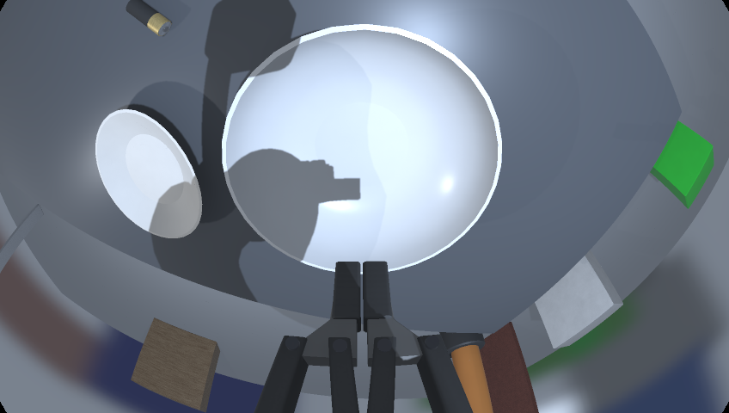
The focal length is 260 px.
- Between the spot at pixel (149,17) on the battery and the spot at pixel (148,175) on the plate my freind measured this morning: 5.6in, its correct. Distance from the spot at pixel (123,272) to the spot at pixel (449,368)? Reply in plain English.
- Straight-line distance, the spot at pixel (449,368) to the spot at pixel (123,272): 89.4in.
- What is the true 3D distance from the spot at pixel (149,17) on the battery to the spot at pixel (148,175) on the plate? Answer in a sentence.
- The spot at pixel (149,17) on the battery and the spot at pixel (148,175) on the plate are 5.6in apart.
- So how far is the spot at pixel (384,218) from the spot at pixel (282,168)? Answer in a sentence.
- The spot at pixel (384,218) and the spot at pixel (282,168) are 3.4in apart.
